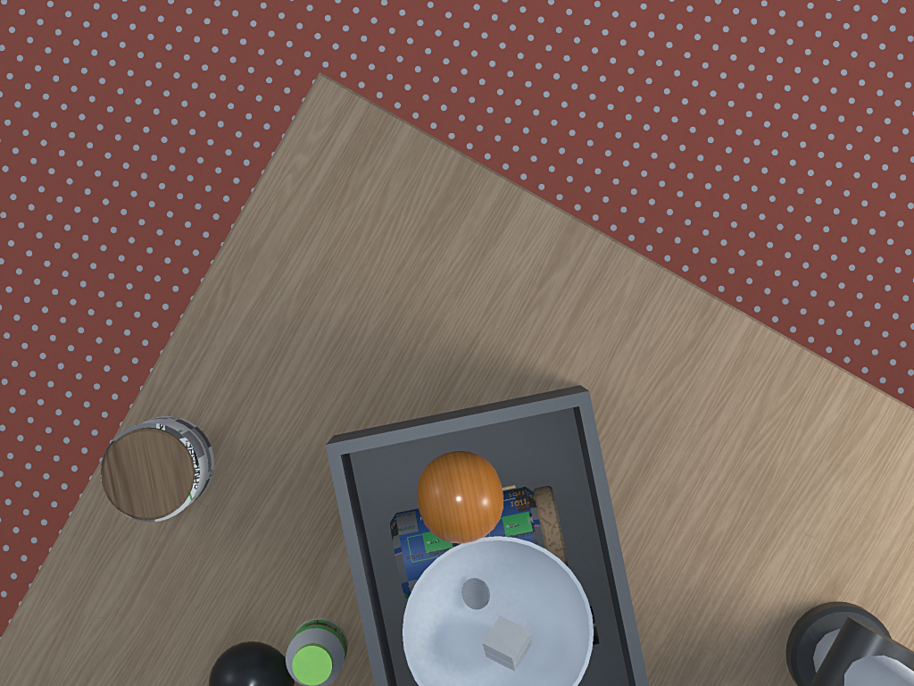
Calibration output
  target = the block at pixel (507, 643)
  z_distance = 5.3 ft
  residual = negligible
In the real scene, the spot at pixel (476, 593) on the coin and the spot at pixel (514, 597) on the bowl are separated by 0.1 ft, point to point.
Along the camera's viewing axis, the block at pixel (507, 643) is 5.3 ft out.
